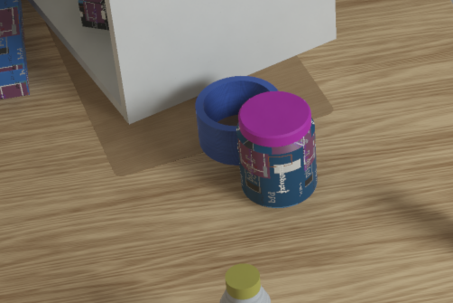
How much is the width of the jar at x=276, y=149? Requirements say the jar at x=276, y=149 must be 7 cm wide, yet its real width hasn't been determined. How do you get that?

Depth ≈ 134.1 cm
Edges: (238, 151), (315, 148)
Span in the image = sqrt((315 - 238)^2 + (151 - 148)^2) = 77 px
Focal length ≈ 1340 px
Real span = depth * span in the image / focal length = 134.1 * 77 / 1340 = 7.7 cm
